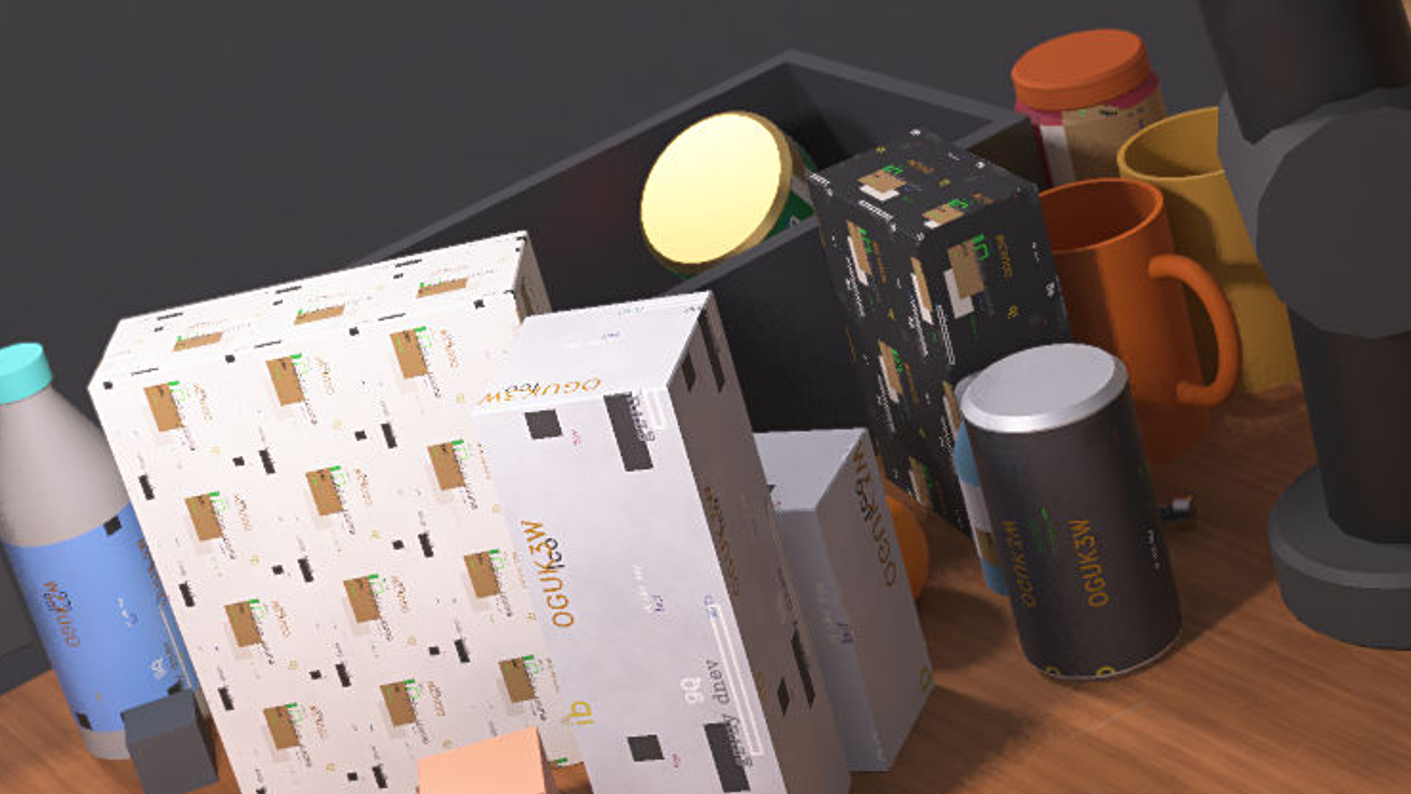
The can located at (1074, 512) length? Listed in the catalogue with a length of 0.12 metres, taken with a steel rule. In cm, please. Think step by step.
True size = 12.0 cm (given)
So the length is 12.0 cm.
